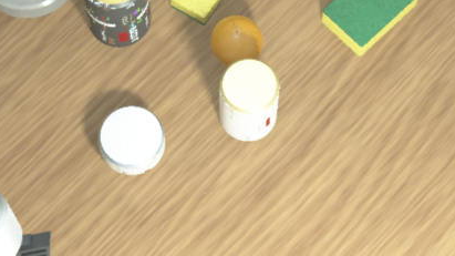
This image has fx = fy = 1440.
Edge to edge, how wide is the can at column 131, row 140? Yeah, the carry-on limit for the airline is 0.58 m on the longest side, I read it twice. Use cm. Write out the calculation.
Distance ≈ 183.8 cm
Edges: (99, 140), (164, 140)
Size in the image = 164 − 99 = 65 px
Actual size = distance × size in the image ÷ focal length = 183.8 × 65 ÷ 1440 = 8.3 cm
